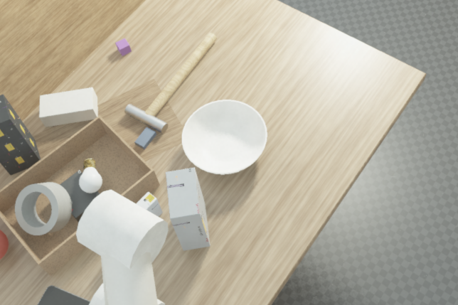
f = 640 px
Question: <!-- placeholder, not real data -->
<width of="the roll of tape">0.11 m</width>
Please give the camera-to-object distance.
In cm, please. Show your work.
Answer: Real size: about 11.9 cm
Edge pixels: (16, 213), (71, 202)
Apparent size = sqrt((71 - 16)^2 + (213 - 202)^2) = 56 px
Depth = focal length * real size / apparent size = 640 * 11.9 / 56 = 136.0 cm
